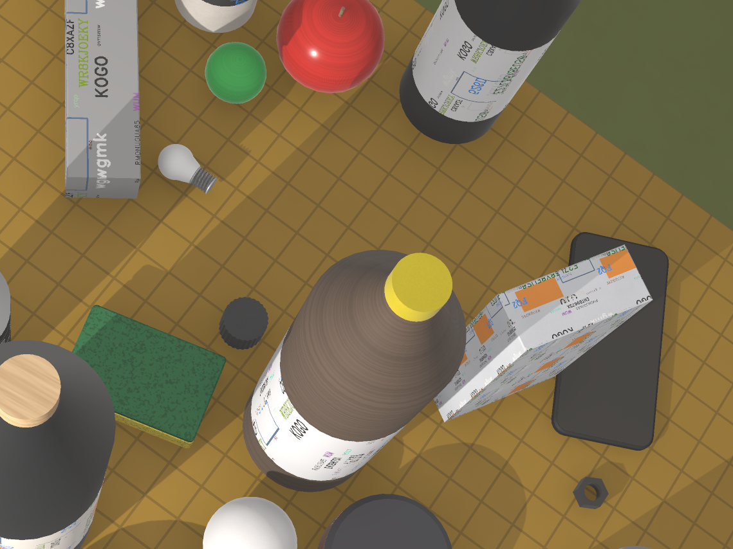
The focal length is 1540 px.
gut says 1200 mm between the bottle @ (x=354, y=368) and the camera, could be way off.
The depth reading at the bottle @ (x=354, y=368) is 784 mm.
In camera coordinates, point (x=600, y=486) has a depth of 1048 mm.
